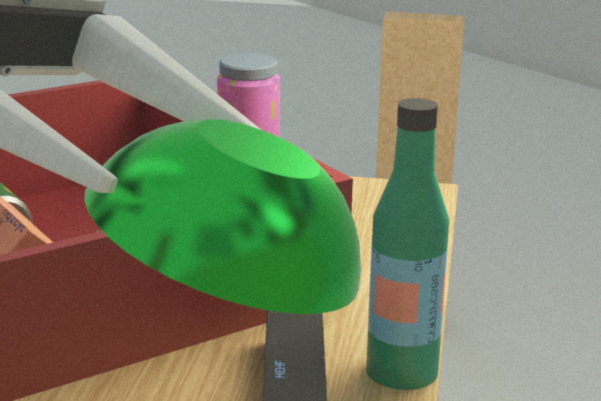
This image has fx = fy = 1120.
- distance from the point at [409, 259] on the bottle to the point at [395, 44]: 1449 mm.
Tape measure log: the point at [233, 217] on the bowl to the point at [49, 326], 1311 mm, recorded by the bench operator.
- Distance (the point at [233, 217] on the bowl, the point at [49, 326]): 1311 mm.
